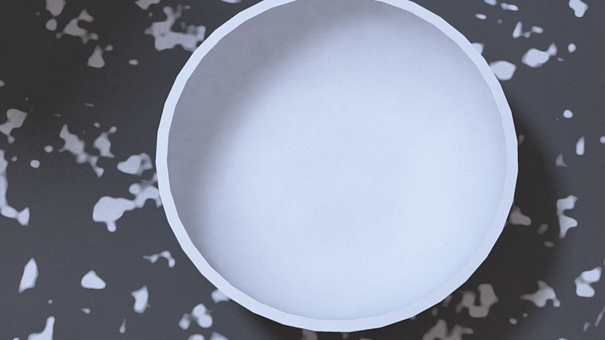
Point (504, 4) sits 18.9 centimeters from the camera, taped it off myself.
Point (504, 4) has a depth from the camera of 18.9 centimeters.
